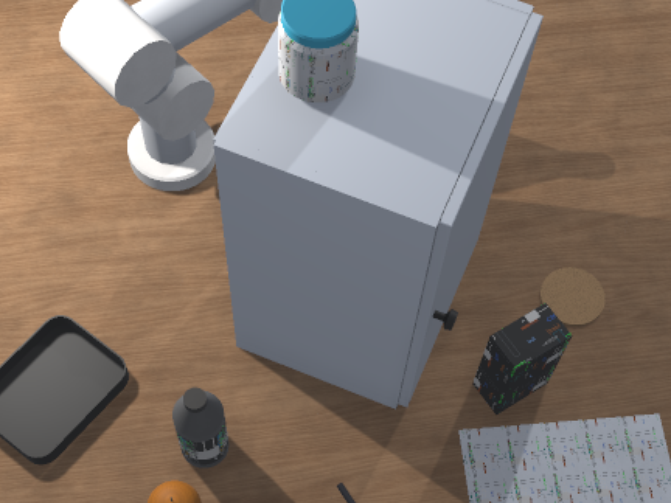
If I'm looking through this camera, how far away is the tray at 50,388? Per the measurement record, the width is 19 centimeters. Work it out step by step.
Physical size ≈ 19.0 cm, as given
Edges: (2, 437), (99, 340)
Apparent size = √((99 - 2)² + (437 - 340)²) = 137 px
Focal length ≈ 1100 px
Distance from the camera = focal length × physical size / apparent size = 1100 × 19.0 / 137 = 152.6 cm
